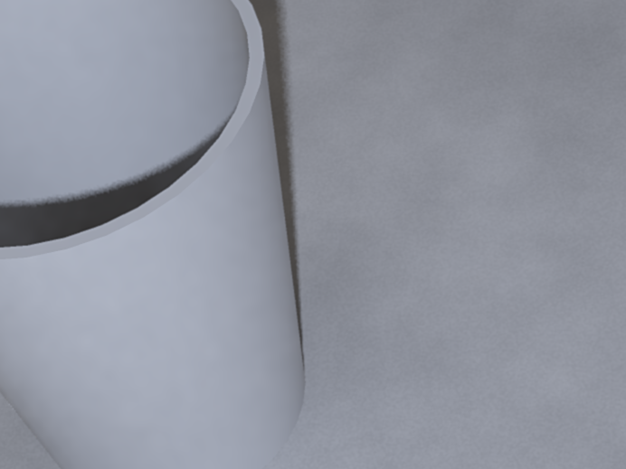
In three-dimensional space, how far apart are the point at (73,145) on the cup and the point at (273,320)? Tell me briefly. Straight line: 6.8 cm.
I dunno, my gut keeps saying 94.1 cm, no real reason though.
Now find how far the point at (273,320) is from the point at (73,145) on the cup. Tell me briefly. Just about 6.8 cm.
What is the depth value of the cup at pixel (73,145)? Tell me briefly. The cup at pixel (73,145) sits about 48 cm away.
